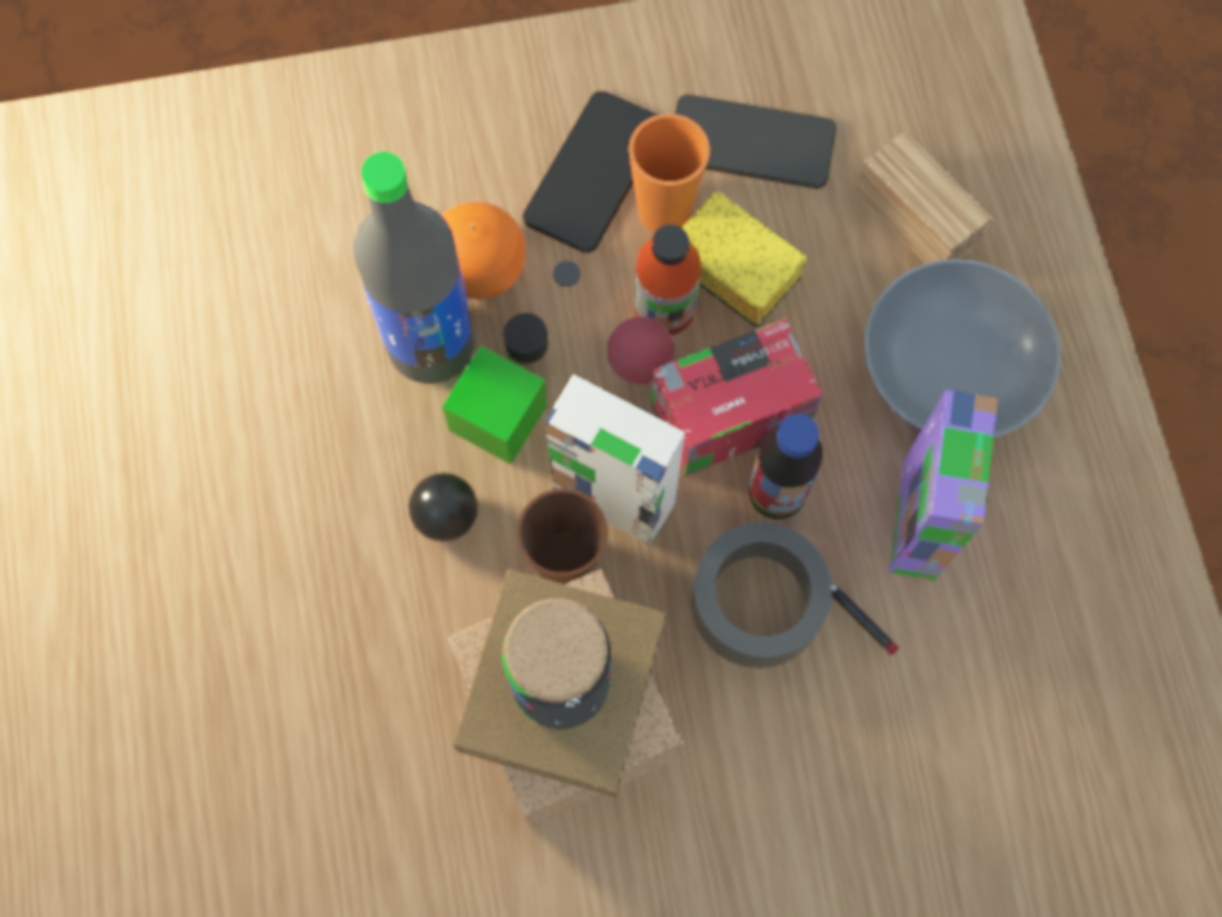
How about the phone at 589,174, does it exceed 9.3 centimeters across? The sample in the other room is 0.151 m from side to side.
no
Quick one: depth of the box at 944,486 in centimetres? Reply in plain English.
The camera is 110 centimeters from the box at 944,486.
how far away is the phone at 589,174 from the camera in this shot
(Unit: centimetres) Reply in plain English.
Roughly 135.9 centimeters from the viewpoint.
